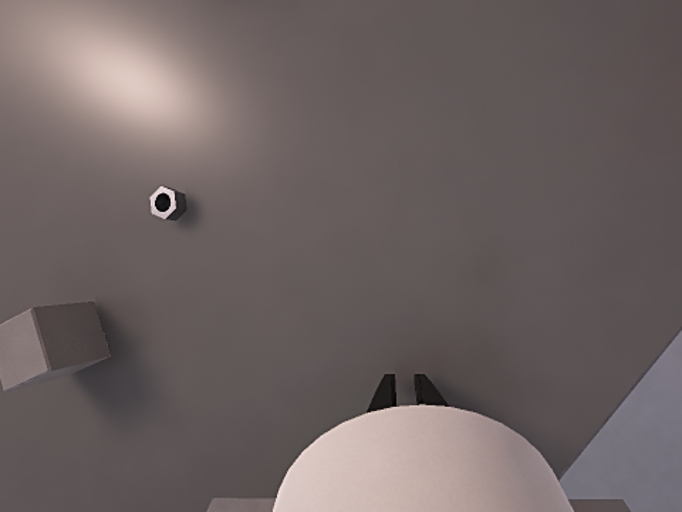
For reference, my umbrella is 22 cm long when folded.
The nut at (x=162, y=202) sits 23 cm from the camera.
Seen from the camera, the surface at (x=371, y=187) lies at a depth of 19 cm.
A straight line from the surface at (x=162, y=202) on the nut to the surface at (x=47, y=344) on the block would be 9 cm long.
